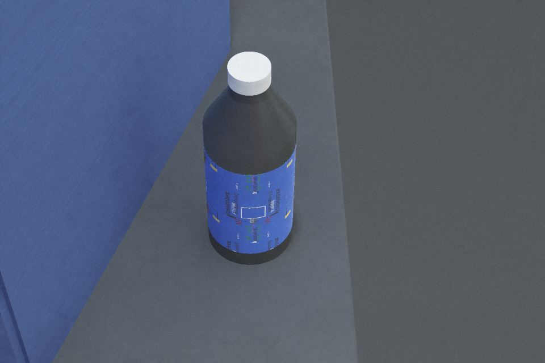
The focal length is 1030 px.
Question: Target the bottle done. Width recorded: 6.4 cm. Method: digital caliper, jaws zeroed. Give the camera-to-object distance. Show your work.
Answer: True span = 6.4 cm (your figure)
Endpoints: (204, 158), (294, 158)
Apparent span = 294 - 204 = 90 px
Distance from the camera = focal length · true span / apparent span = 1030 · 6.4 / 90 = 73.2 cm
